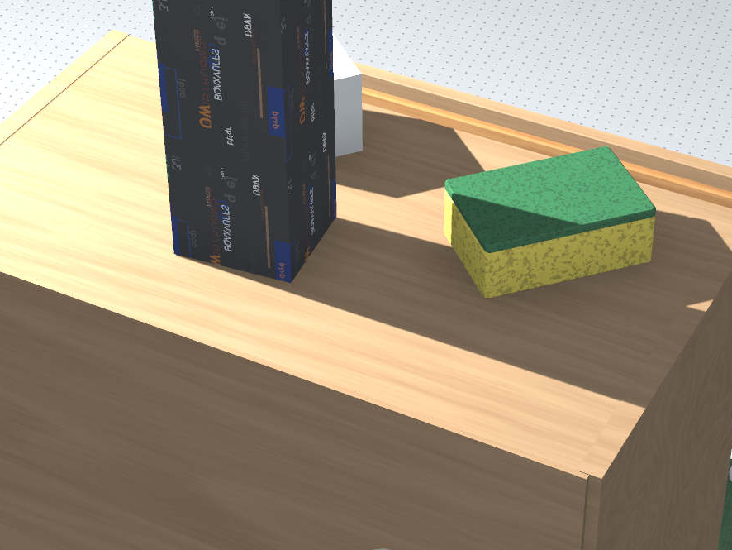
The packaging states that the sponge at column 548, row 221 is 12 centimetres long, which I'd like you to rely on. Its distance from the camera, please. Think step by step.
Actual span = 12.0 cm (given)
Opposite edges: (450, 242), (648, 198)
Span in the image = √((648 − 450)² + (242 − 198)²) = 203 px
Focal length ≈ 1990 px
Depth = focal length × actual span / span in the image = 1990 × 12.0 / 203 = 117.6 cm
